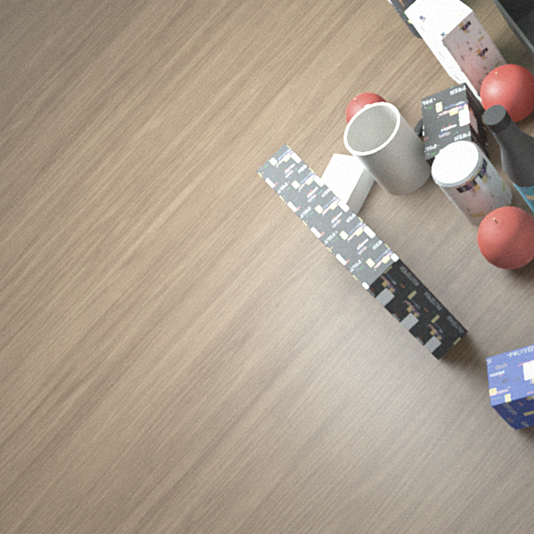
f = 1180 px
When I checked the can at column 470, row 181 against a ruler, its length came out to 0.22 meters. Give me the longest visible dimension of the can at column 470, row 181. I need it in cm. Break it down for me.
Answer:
Actual size ≈ 22.0 cm (your figure)
Answer: 22.0 cm
